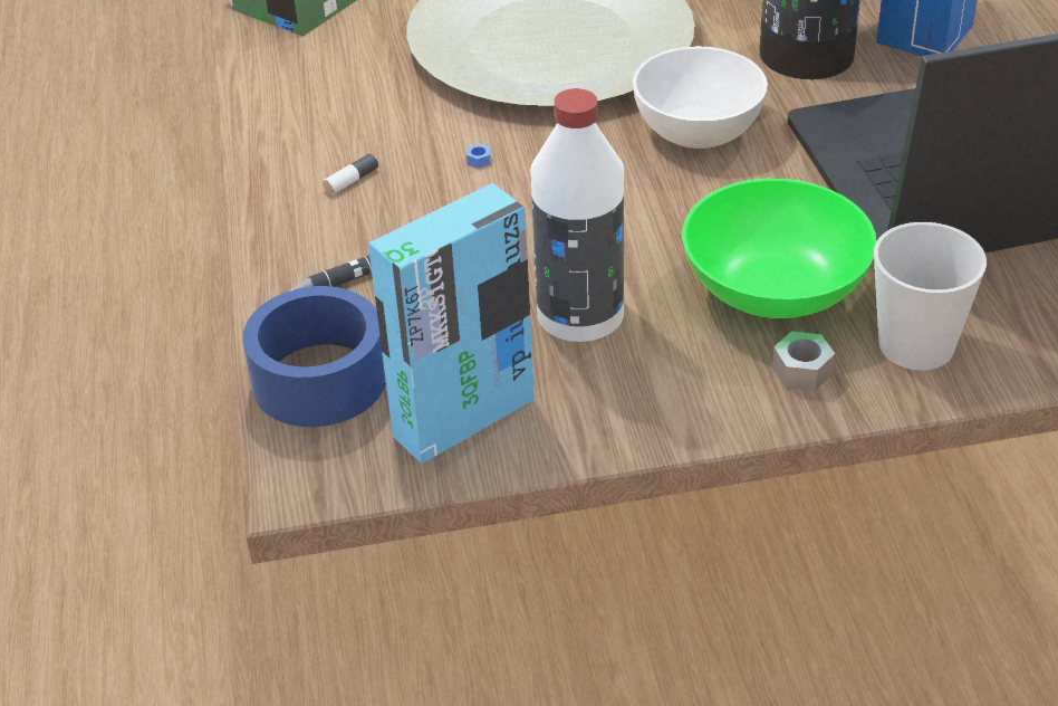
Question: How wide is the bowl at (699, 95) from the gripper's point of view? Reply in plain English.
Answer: I'd estimate 0.11 metres.

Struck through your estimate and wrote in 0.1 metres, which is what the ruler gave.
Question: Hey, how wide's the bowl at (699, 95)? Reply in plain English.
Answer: It's 0.1 metres.

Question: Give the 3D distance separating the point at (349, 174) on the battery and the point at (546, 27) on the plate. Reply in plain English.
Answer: I get 0.26 metres.

